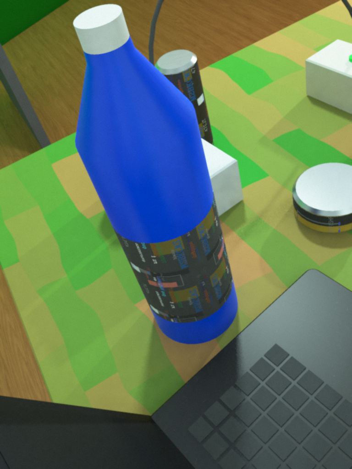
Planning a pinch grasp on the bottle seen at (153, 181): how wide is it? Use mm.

84 millimeters

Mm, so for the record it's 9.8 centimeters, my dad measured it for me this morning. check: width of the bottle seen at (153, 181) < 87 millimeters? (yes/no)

no

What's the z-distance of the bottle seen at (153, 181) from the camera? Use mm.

384 millimeters

